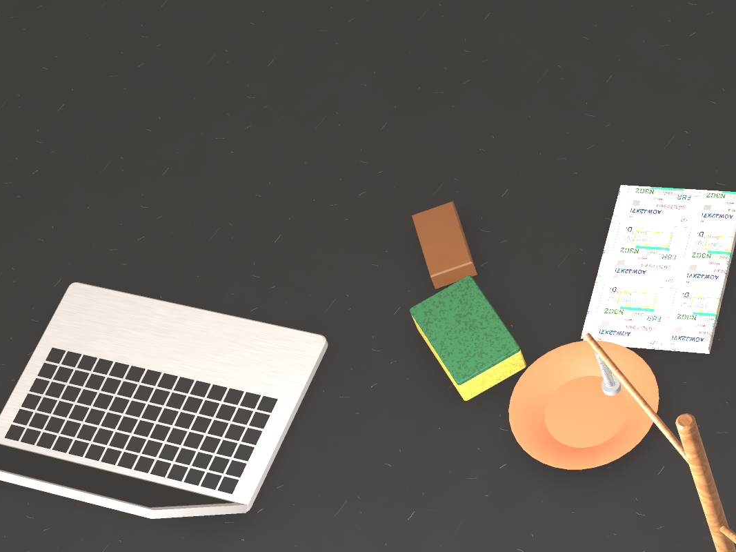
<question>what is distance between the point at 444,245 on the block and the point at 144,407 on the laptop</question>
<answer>0.34 m</answer>
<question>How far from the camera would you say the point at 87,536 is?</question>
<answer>2.77 m</answer>
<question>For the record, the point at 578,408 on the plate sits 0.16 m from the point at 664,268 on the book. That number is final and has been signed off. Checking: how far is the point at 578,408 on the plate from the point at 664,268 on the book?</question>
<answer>0.16 m</answer>
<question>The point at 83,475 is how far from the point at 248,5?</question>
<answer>0.61 m</answer>
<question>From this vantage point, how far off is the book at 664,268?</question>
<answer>2.59 m</answer>
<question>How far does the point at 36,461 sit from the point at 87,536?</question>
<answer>0.08 m</answer>
